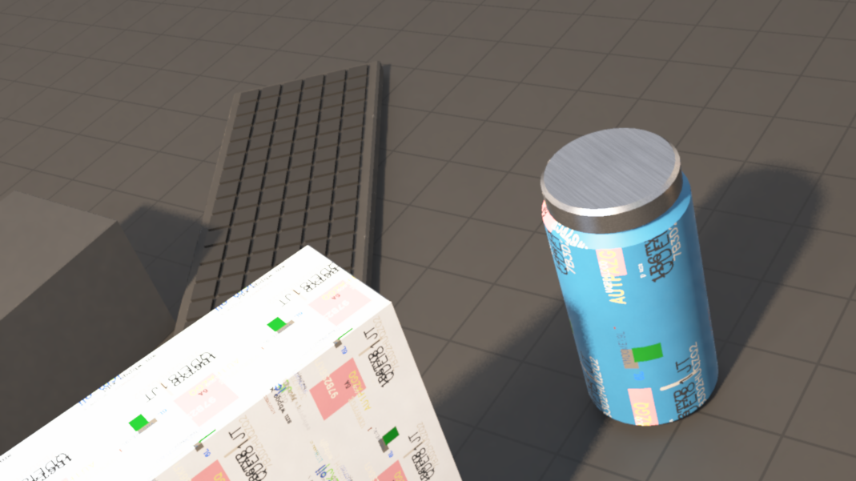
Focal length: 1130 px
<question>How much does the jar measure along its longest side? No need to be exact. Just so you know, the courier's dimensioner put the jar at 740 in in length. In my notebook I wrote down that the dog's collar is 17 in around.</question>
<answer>Roughly 6 in. The 740 in figure must have the wrong number or unit.</answer>
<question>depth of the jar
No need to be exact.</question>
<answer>The camera is 21 in from the jar.</answer>
